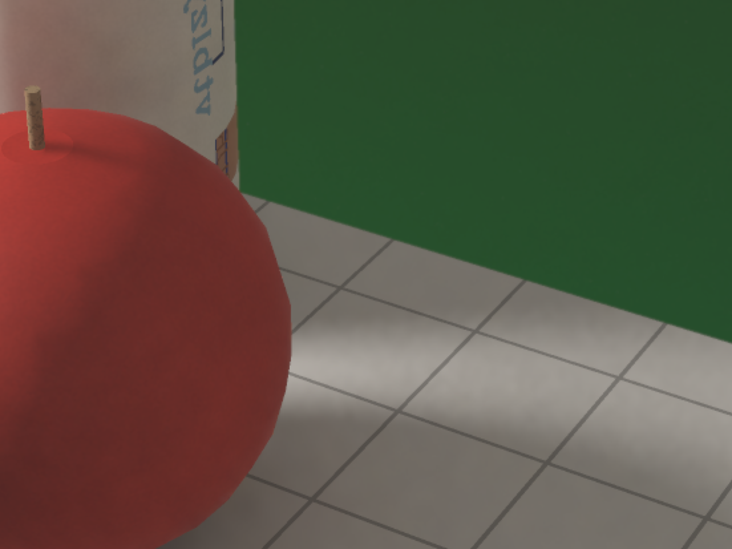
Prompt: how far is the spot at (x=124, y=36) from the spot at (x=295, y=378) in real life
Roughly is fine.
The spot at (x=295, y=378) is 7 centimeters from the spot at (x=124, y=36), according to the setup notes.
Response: The stated value is 7 centimeters.

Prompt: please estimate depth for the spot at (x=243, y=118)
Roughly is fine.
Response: The depth is 237 centimeters.

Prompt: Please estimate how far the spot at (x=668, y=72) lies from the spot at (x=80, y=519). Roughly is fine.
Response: 218 centimeters

